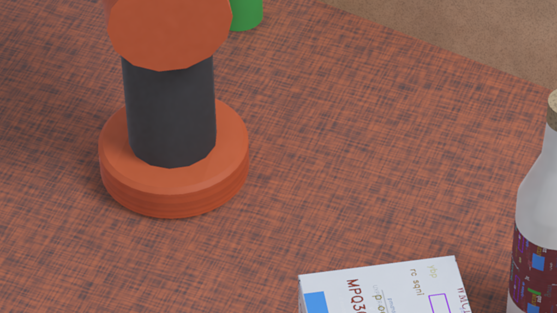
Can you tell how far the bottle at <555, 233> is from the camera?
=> The range from the camera to the bottle at <555, 233> is 1.44 m.
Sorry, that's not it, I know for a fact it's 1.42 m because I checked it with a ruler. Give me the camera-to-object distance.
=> In camera coordinates, the bottle at <555, 233> has a depth of 1.42 m.
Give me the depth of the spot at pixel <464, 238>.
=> The spot at pixel <464, 238> has a depth from the camera of 1.6 m.
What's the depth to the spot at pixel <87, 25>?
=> The spot at pixel <87, 25> has a depth from the camera of 1.79 m.
